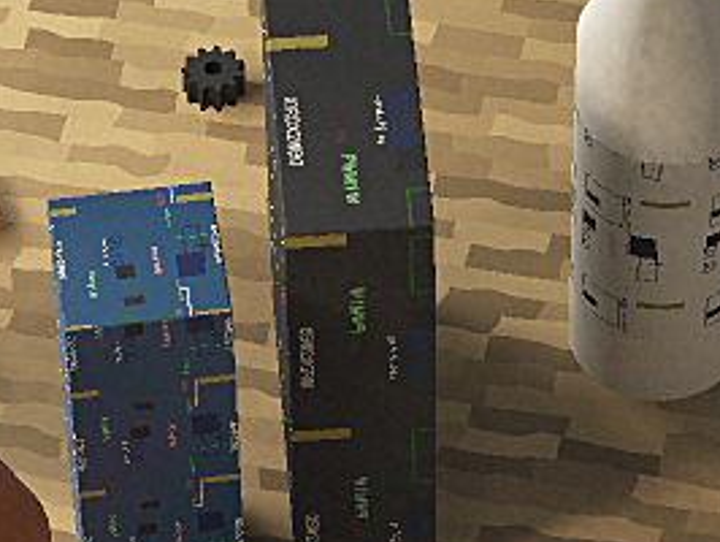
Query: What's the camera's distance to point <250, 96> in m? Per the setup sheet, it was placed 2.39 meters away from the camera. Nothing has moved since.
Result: 2.39 meters
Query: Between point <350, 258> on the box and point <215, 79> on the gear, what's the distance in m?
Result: ~0.34 meters
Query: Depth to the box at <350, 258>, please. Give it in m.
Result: ~2.06 meters
